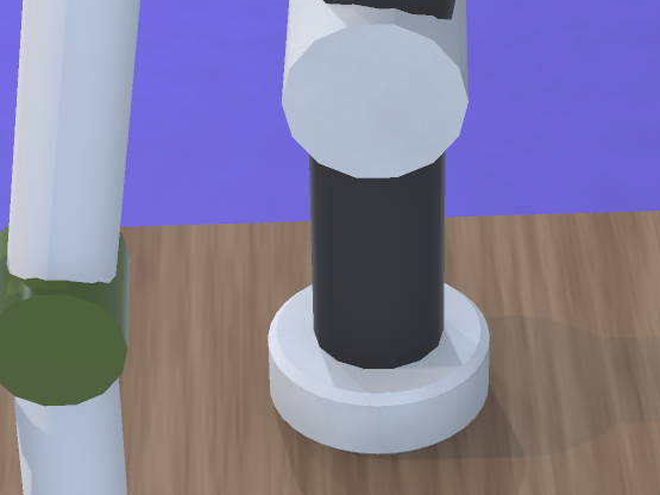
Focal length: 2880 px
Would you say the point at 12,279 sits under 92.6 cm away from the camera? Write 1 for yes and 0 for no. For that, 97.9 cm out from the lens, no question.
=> 0
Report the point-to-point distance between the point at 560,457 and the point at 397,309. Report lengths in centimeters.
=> Approximately 9 cm.
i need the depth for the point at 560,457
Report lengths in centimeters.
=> Approximately 114.6 cm.
